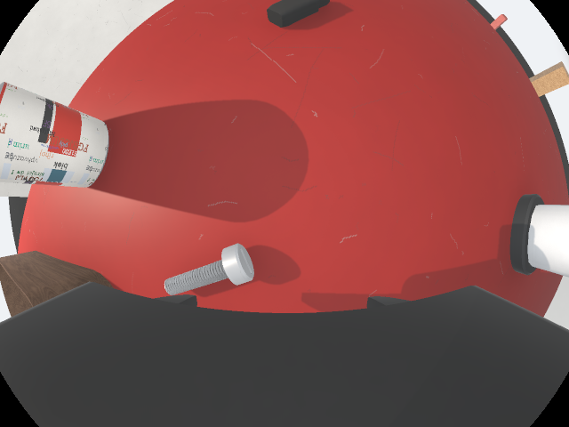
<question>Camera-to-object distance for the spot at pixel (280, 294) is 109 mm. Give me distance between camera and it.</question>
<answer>109 mm</answer>
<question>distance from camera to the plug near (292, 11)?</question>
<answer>88 mm</answer>
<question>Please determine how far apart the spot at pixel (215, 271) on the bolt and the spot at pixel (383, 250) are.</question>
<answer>93 mm</answer>
